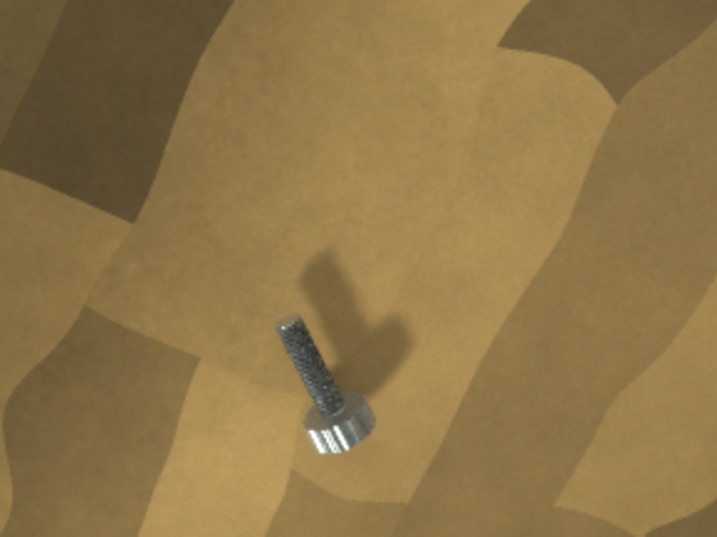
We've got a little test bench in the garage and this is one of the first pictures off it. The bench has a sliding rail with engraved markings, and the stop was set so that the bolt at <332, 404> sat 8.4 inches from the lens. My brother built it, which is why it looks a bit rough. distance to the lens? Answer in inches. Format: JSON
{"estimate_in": 8.4}
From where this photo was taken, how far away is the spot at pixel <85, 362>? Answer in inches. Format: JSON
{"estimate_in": 8.6}
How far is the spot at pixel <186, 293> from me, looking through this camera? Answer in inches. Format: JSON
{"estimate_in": 8.4}
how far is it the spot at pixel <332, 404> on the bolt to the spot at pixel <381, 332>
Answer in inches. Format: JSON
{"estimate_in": 0.7}
